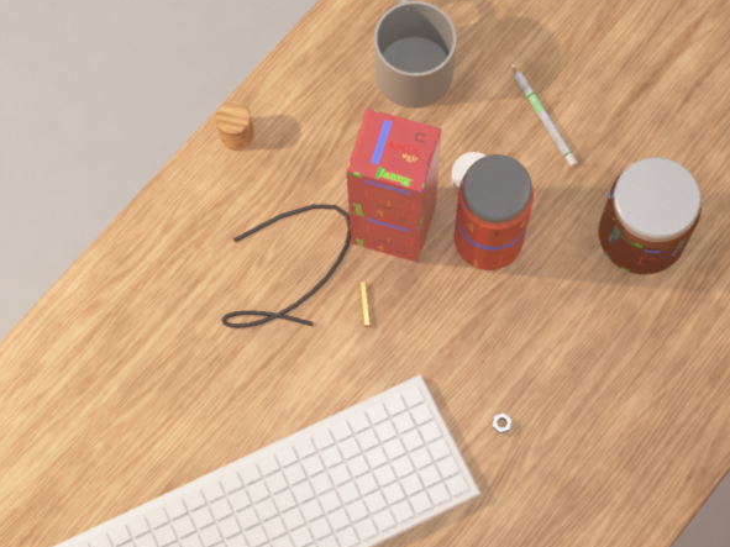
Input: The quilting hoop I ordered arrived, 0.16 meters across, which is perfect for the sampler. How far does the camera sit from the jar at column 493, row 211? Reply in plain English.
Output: 1.52 meters, roughly.
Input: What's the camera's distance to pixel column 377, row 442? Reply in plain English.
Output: Close to 1.59 meters.
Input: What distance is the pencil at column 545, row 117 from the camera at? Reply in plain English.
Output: About 1.7 meters from the camera.
